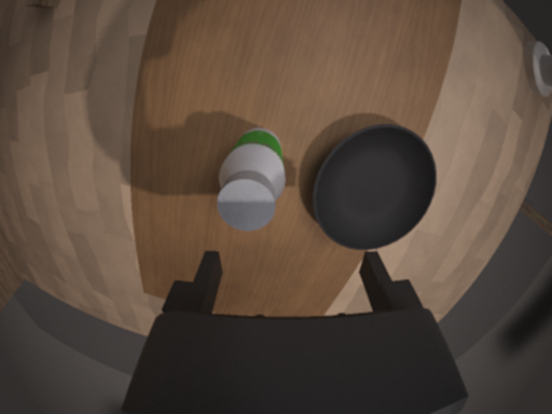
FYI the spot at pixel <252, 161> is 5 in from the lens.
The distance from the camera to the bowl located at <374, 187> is 9.1 in.
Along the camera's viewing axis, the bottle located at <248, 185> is 4.3 in out.
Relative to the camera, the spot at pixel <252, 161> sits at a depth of 5 in.
